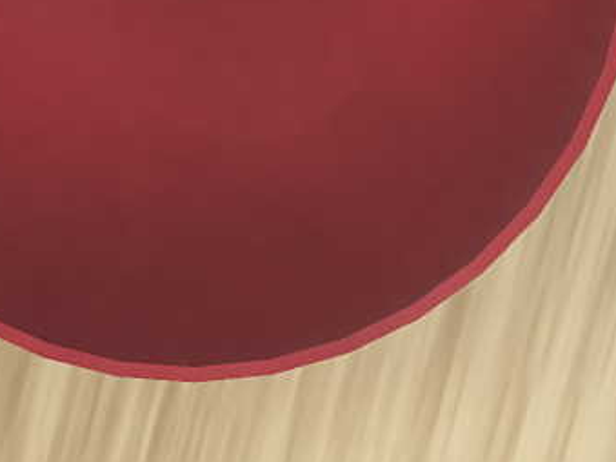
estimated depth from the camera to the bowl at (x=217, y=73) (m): 0.212
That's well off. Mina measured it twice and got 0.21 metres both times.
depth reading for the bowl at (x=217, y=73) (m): 0.21
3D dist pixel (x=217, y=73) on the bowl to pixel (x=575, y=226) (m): 0.101
